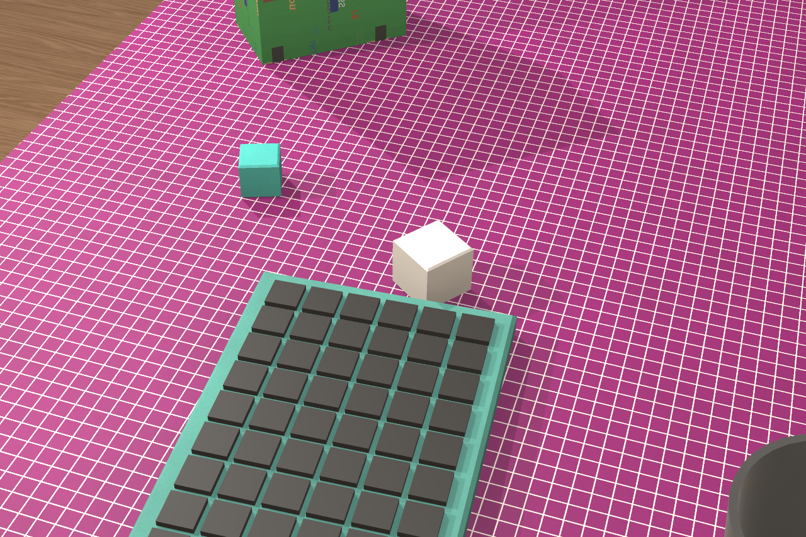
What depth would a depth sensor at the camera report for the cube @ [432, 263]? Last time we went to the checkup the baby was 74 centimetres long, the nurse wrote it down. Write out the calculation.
Physical size ≈ 4.0 cm
Endpoints: (393, 260), (472, 262)
Apparent size = sqrt((472 - 393)^2 + (262 - 260)^2) = 79 px
Focal length ≈ 1130 px
Distance = focal length * physical size / apparent size = 1130 * 4.0 / 79 = 57.2 cm
